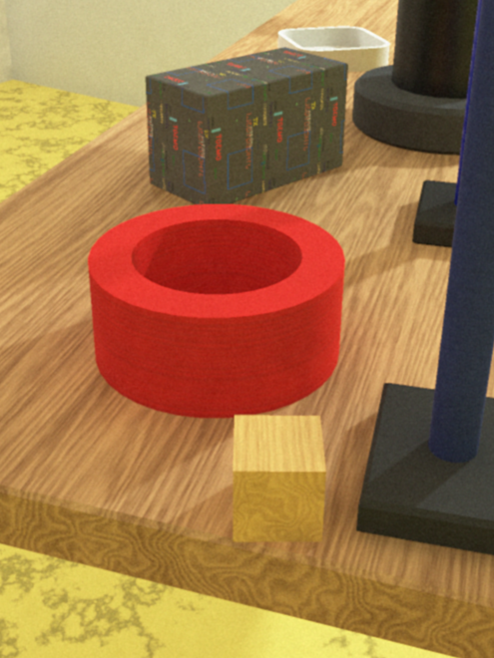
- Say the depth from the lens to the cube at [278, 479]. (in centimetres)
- 30.3 centimeters.
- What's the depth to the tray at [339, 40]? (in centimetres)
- 93.3 centimeters.
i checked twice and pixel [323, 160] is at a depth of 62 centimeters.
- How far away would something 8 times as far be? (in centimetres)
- 496 centimeters.
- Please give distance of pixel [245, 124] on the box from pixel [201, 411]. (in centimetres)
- 24.1 centimeters.
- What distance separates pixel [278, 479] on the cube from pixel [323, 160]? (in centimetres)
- 35.9 centimeters.
